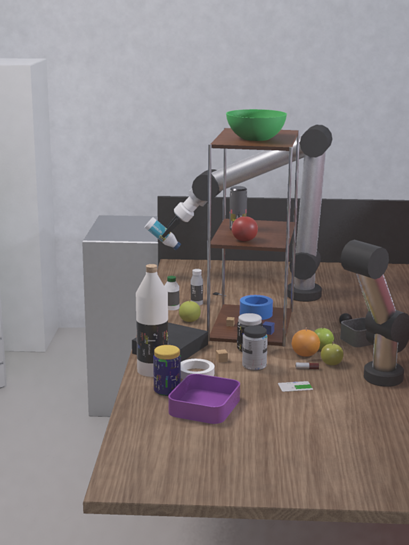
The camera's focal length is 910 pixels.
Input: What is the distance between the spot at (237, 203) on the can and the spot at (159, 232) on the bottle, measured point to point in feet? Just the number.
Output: 1.7
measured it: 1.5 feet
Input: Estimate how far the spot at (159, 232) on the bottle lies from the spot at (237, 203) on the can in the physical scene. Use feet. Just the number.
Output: 1.5
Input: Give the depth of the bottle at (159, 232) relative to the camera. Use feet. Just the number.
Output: 9.5
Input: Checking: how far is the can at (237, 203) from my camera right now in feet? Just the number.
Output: 8.2
